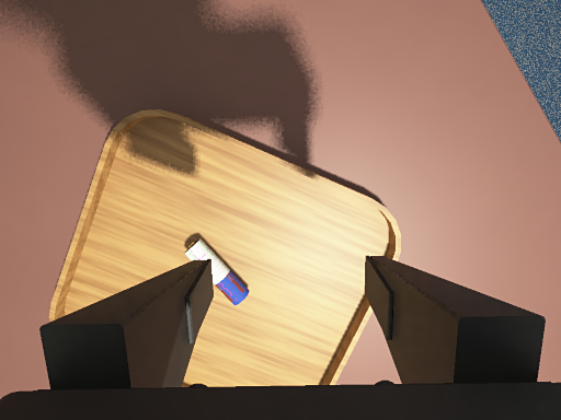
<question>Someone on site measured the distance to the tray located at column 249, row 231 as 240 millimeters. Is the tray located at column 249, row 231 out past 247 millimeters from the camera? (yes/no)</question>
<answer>No.</answer>
